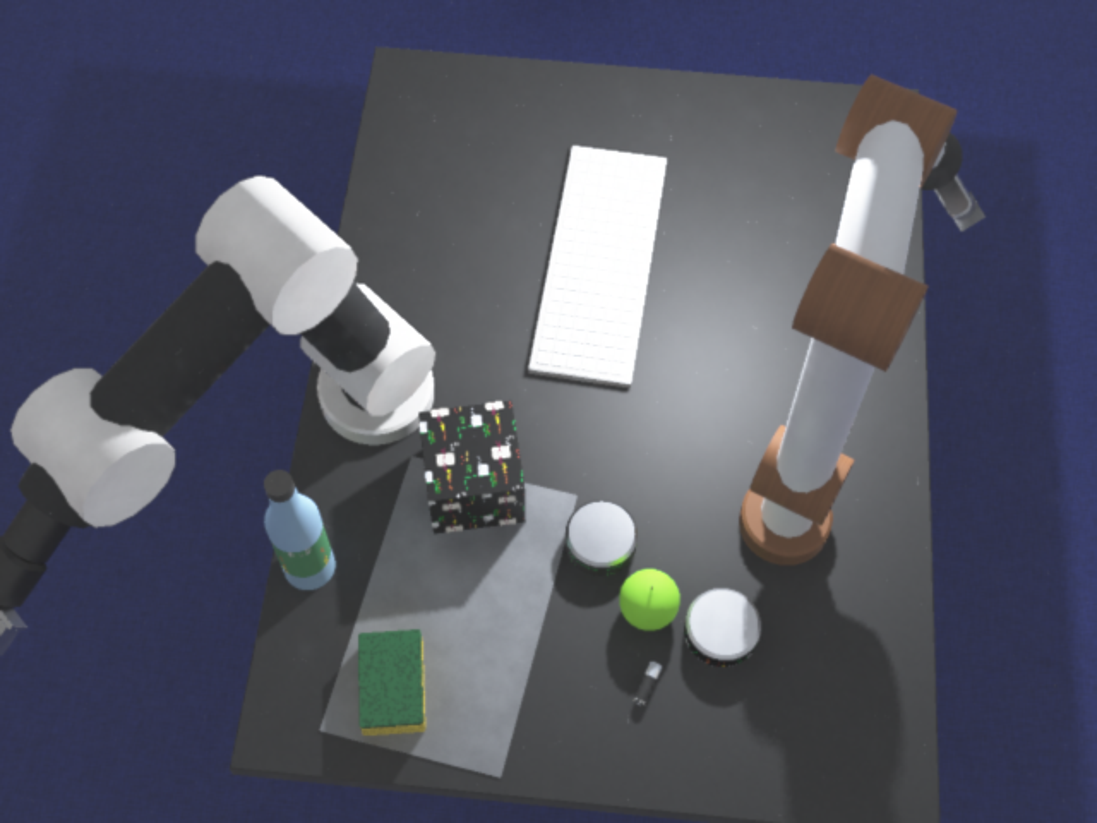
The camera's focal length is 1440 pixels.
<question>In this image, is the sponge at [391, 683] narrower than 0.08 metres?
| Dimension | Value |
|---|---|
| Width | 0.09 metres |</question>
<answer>nope</answer>
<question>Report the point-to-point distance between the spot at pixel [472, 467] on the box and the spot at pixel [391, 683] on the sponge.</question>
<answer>0.32 metres</answer>
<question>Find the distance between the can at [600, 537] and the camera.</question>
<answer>2.1 metres</answer>
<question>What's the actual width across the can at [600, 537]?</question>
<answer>0.1 metres</answer>
